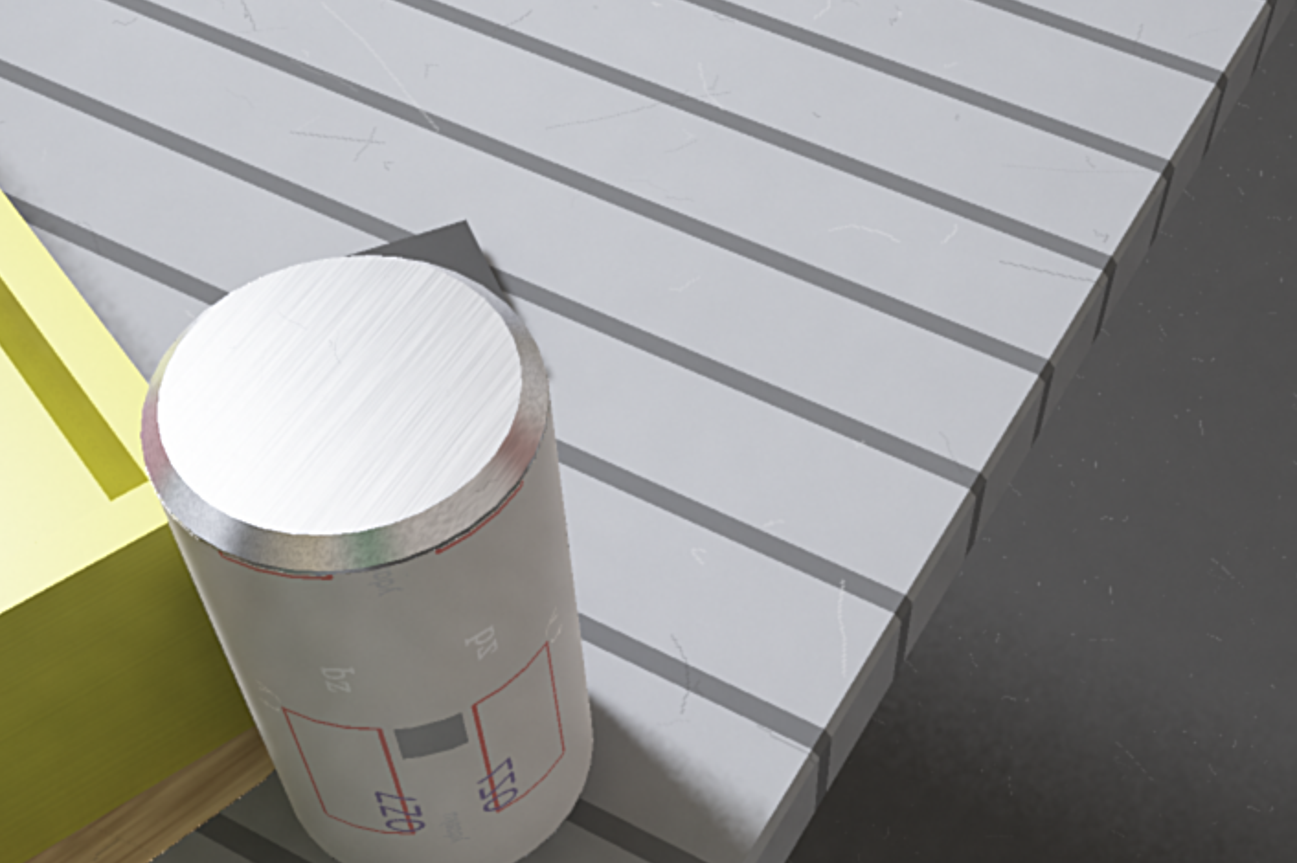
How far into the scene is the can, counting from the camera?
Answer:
28 cm.
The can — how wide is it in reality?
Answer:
6.3 cm.
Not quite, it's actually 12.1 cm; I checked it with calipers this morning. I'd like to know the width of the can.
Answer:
12.1 cm.
